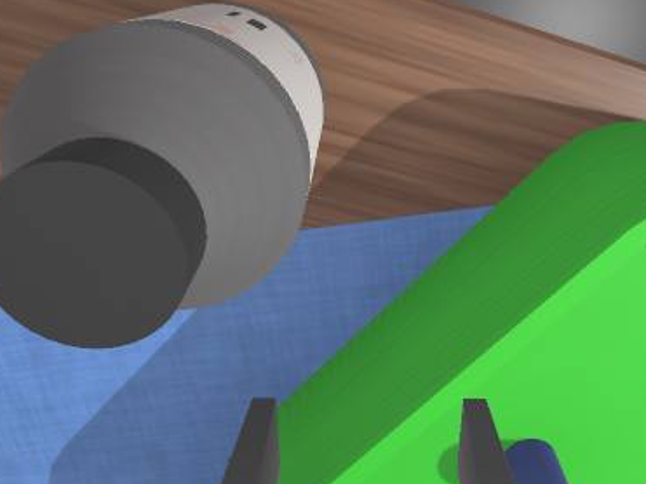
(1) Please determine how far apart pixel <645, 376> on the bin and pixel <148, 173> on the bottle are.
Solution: approximately 0.222 m
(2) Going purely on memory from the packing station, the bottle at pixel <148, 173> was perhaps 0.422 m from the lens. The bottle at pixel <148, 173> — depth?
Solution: approximately 0.094 m
